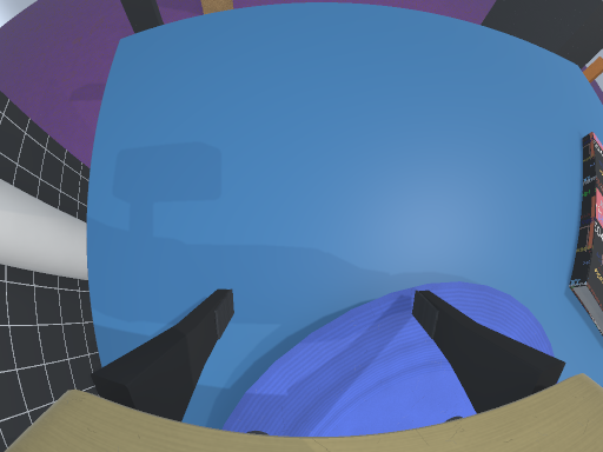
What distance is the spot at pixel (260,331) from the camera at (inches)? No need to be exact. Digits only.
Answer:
5
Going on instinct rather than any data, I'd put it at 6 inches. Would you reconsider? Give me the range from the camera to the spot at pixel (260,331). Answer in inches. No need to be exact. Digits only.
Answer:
5
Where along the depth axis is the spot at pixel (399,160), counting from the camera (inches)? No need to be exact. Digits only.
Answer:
7
